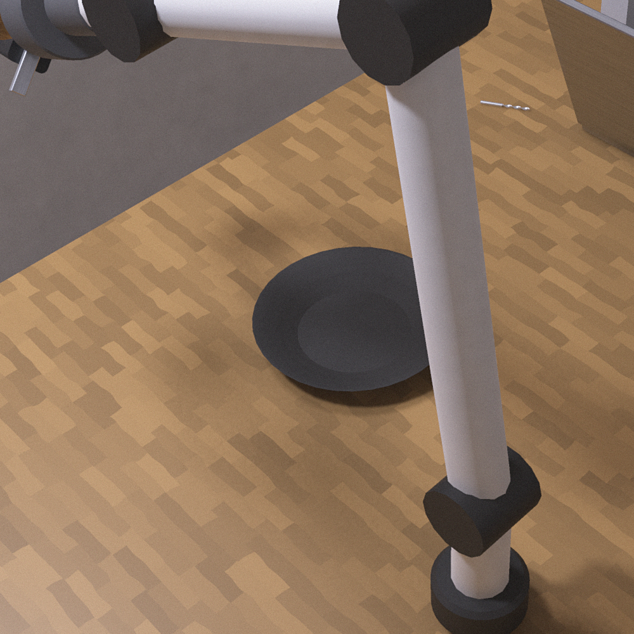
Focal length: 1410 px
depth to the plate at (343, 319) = 1228 mm
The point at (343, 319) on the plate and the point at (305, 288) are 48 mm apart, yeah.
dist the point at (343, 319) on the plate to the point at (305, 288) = 48 mm
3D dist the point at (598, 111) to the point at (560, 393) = 321 mm
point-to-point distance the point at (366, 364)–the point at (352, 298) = 80 mm
